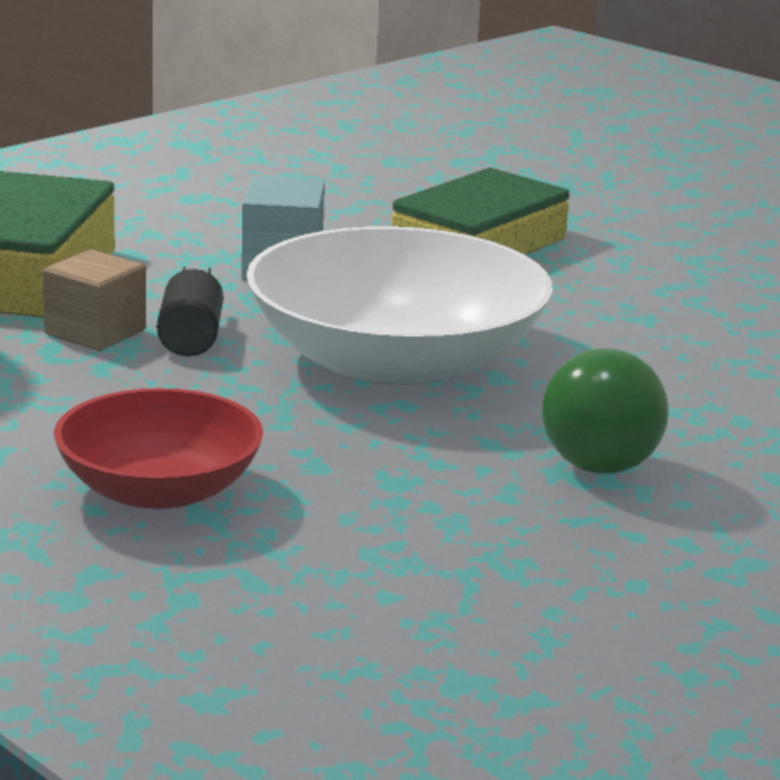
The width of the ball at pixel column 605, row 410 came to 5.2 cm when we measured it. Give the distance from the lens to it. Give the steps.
Actual span ≈ 5.2 cm (from the question)
Edge pixels: (543, 411), (668, 411)
Apparent span = 668 - 543 = 125 px
Focal length ≈ 1950 px
Depth = focal length · actual span / apparent span = 1950 · 5.2 / 125 = 81.1 cm
